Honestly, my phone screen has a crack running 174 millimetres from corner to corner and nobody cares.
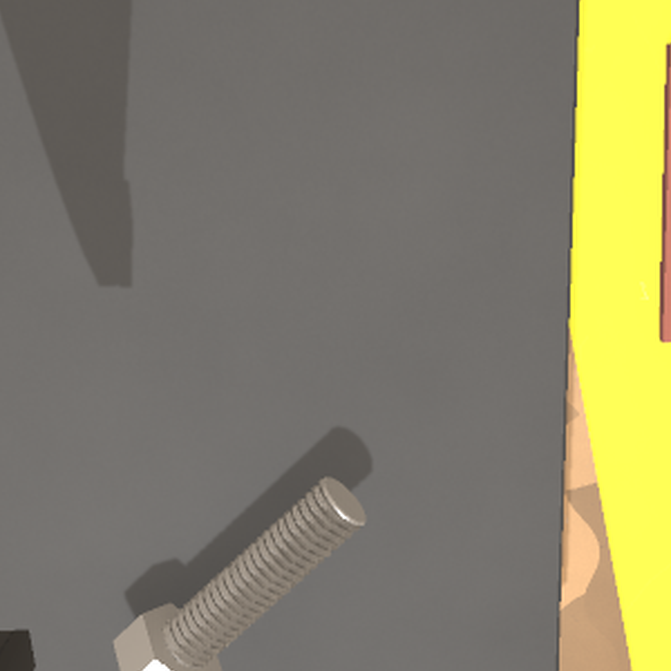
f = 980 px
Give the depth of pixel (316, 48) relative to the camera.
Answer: approx. 167 millimetres
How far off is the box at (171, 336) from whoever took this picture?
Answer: approx. 183 millimetres
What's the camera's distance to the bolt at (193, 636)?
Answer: approx. 188 millimetres
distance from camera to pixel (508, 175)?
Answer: approx. 173 millimetres
